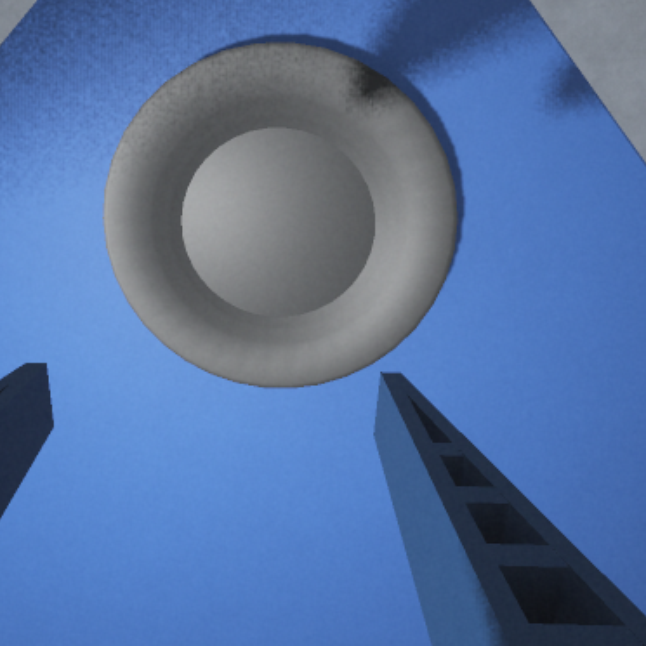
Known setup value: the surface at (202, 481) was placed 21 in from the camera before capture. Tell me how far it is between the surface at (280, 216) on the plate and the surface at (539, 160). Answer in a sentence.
I get 8.2 in.
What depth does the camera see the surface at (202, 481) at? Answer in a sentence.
That's 21 in.
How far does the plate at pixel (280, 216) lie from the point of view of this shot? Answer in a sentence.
The depth is 16.5 in.
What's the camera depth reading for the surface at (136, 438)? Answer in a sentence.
That's 20.1 in.
